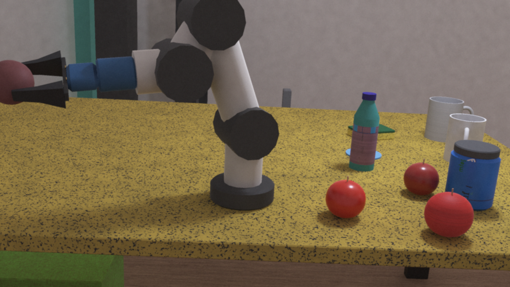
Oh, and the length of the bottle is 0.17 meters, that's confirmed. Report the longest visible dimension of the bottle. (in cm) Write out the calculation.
Physical size ~ 17.0 cm (your figure)
No estimate is needed, so the answer is 17.0 cm.
